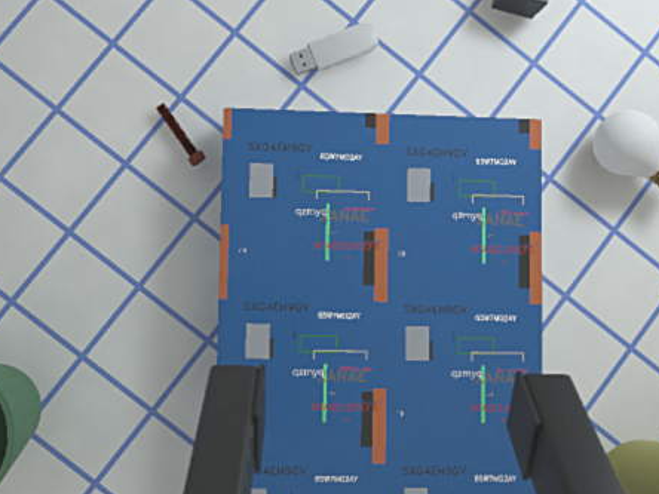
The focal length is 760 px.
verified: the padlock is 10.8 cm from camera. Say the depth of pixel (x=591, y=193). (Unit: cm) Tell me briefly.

It's roughly 44.7 centimetres from the lens.

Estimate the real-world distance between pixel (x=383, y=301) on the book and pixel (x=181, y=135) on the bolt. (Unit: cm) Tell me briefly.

approx 14.3 centimetres

